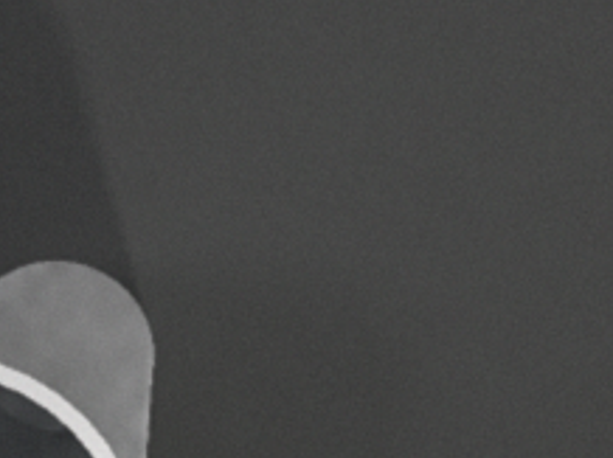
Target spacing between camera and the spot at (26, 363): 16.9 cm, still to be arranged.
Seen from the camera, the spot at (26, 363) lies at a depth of 17.4 cm.
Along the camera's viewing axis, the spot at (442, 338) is 26 cm out.
